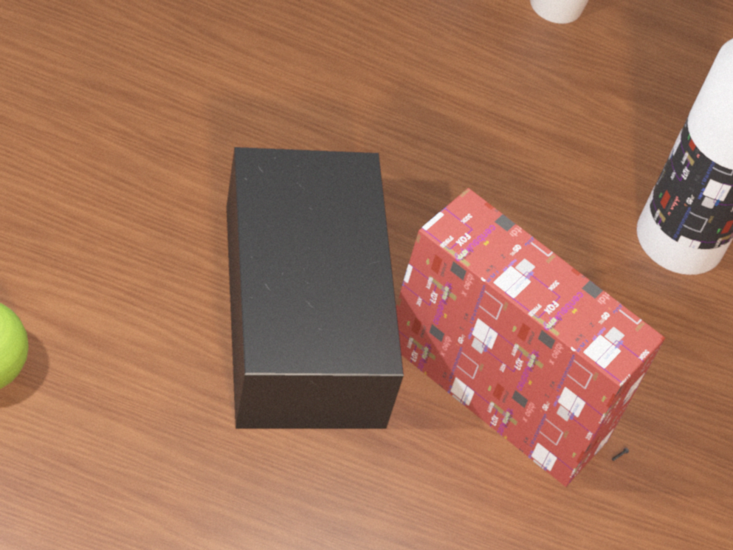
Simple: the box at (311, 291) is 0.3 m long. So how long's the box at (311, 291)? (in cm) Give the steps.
Real span: about 30.0 cm (from the question)
No estimate is needed, so the answer is 30.0 cm.
